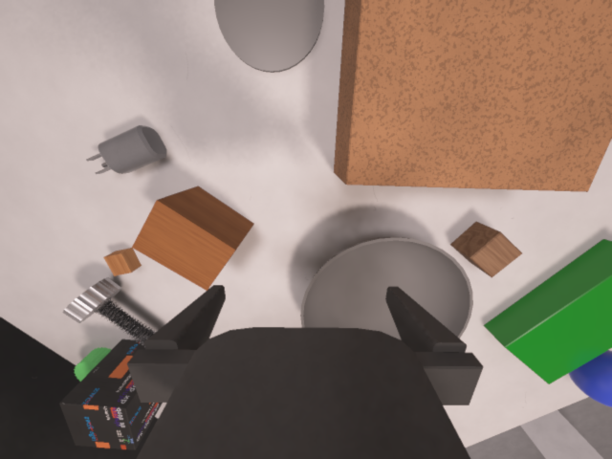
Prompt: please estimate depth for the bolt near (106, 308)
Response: 25.5 cm.

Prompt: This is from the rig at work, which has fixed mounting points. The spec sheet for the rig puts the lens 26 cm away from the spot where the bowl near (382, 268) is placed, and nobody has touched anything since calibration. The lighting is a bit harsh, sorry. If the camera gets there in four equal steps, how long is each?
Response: 6.5 cm.

